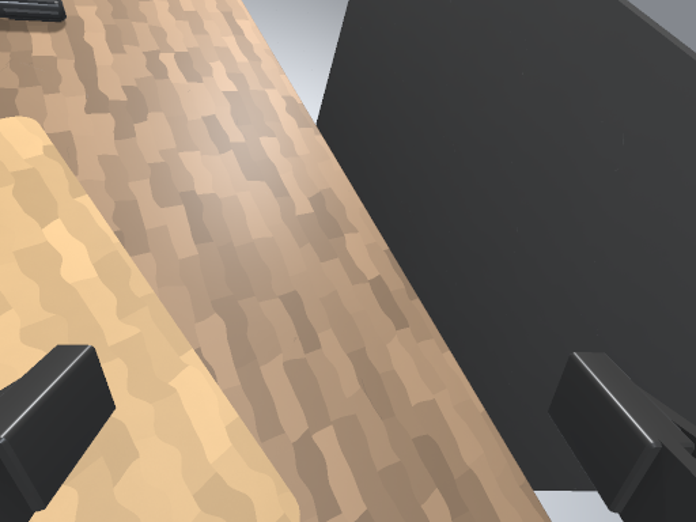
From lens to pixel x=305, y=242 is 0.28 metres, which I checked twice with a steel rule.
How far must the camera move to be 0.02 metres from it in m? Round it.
0.26 metres.
